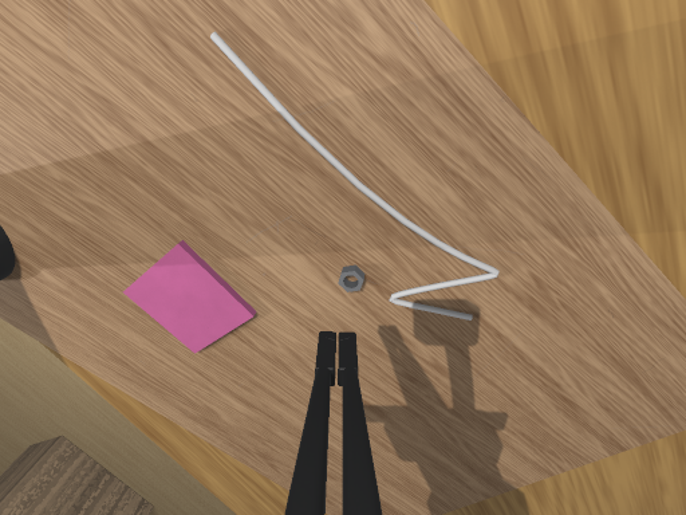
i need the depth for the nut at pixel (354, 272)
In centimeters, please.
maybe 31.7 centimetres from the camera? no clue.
23.2

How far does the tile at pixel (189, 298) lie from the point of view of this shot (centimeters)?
26.8

